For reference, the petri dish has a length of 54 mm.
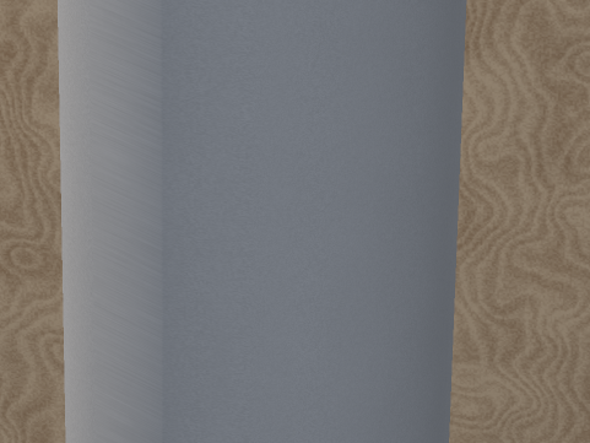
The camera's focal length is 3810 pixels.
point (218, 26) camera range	650 mm
